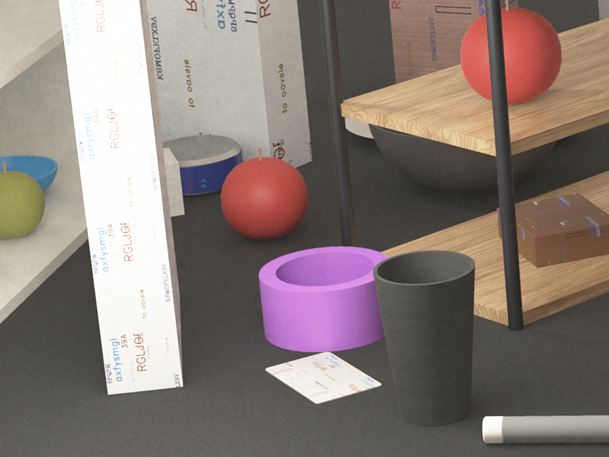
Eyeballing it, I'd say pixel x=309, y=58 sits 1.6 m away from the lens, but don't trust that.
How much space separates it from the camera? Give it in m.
2.86
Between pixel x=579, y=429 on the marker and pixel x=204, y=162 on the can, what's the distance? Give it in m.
0.68
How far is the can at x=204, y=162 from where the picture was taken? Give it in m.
2.43
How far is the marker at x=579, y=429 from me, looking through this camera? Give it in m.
1.84
